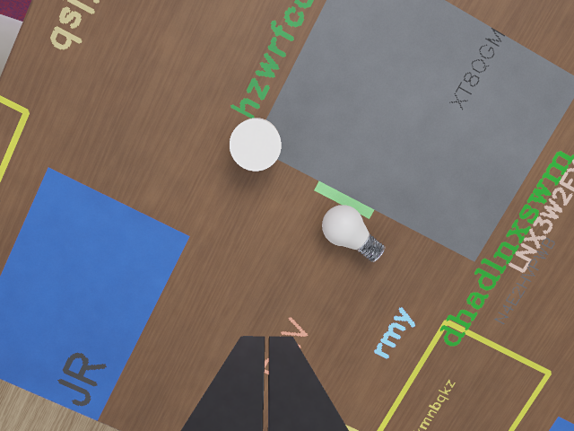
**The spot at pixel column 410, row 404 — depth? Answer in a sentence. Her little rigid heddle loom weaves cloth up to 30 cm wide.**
Seen from the camera, the spot at pixel column 410, row 404 lies at a depth of 38.2 cm.

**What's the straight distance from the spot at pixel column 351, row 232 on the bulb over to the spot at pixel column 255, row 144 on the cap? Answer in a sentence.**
A string stretched from the spot at pixel column 351, row 232 on the bulb to the spot at pixel column 255, row 144 on the cap would measure 7.9 cm.

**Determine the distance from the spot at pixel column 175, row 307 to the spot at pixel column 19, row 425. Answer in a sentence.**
As the crow flies, the spot at pixel column 175, row 307 to the spot at pixel column 19, row 425 is 97.5 cm.

